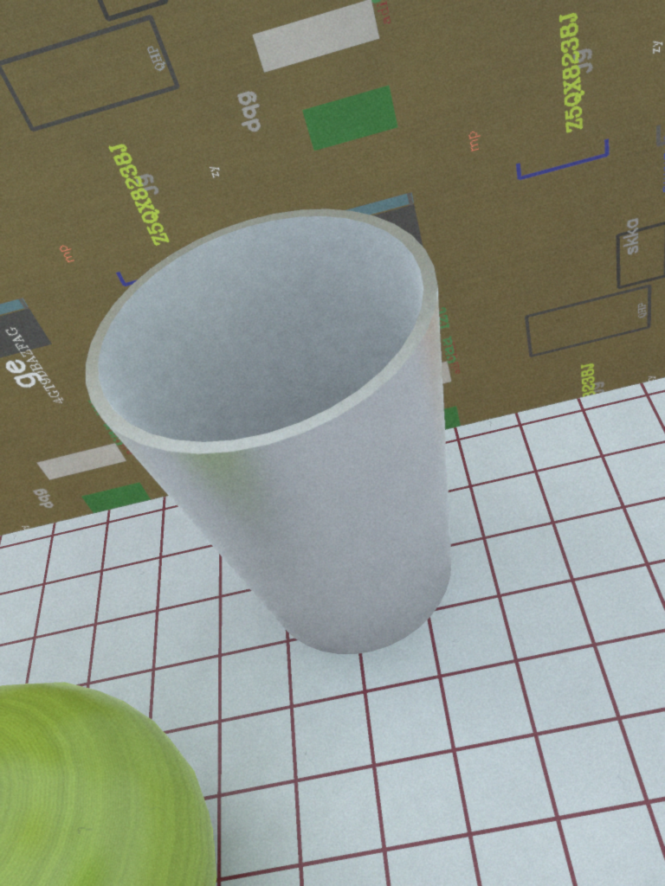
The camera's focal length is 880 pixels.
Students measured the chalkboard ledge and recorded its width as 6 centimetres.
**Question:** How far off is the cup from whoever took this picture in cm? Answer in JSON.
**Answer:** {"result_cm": 24.4}

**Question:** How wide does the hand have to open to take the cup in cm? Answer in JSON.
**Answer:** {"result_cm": 7.4}

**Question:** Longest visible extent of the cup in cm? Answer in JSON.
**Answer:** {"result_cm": 10.8}

